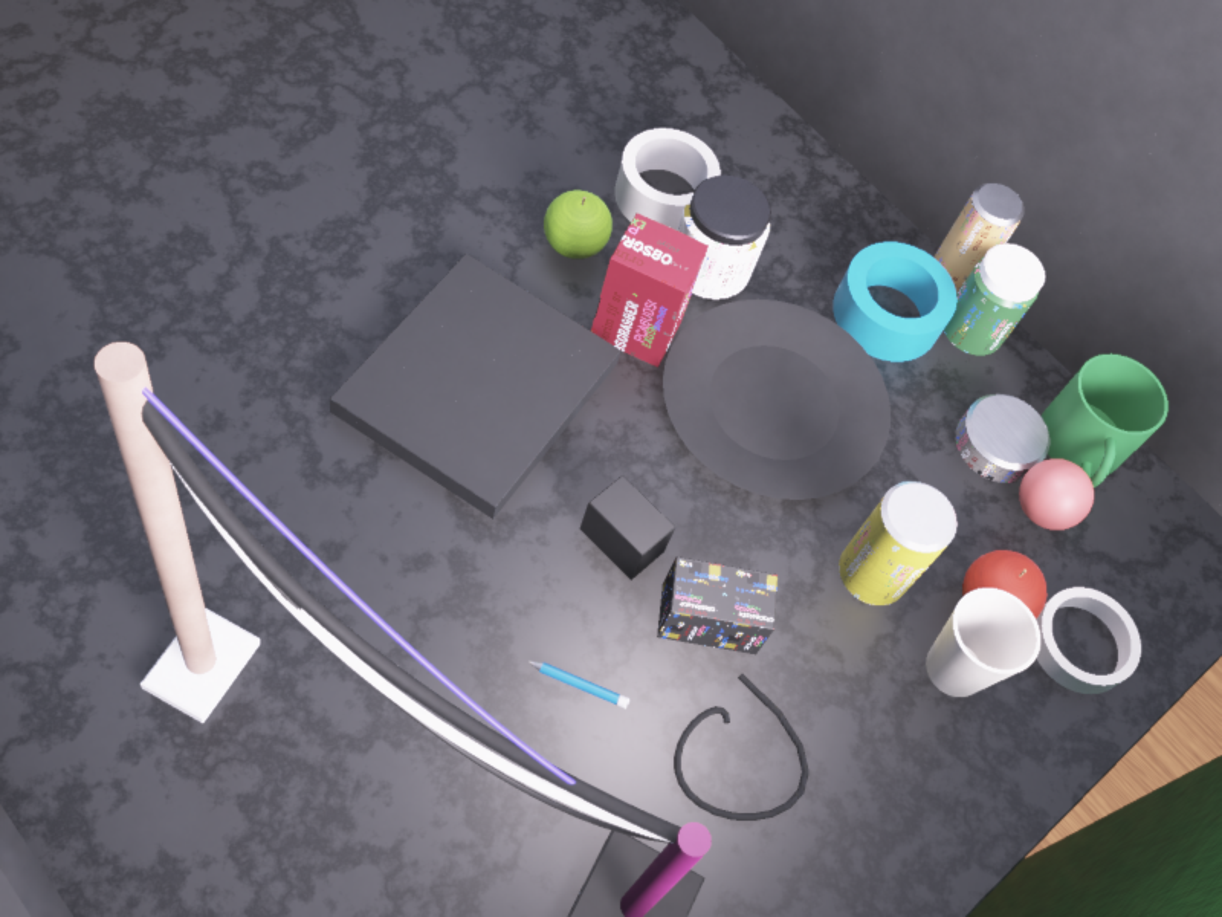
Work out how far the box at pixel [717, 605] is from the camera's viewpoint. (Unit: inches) 43.8 inches
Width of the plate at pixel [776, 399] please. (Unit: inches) 8.9 inches
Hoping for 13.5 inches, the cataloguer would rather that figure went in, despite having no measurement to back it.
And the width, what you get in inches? 8.9 inches
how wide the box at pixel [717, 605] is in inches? 3.7 inches
